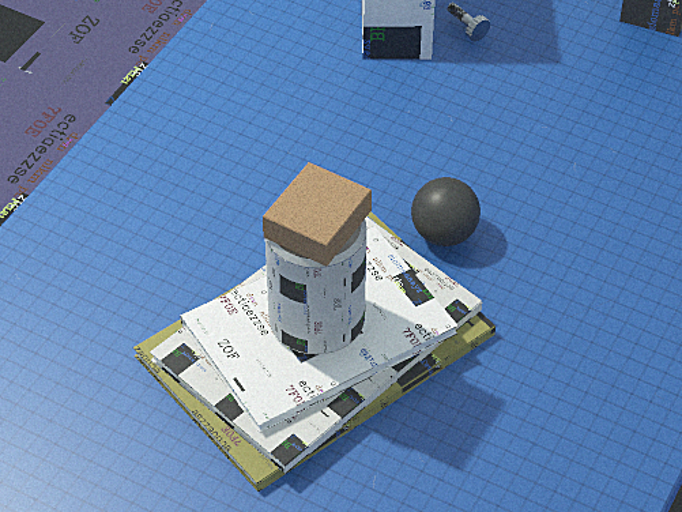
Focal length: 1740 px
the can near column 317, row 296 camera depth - 4.1 feet
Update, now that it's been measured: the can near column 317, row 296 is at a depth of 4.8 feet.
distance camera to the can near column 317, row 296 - 4.8 feet
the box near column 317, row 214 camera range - 4.7 feet
